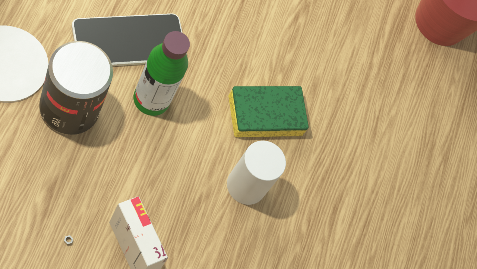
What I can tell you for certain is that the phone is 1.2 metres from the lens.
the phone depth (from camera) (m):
1.2
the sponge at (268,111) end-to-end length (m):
0.08
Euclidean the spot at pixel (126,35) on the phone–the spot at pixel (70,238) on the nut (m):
0.25
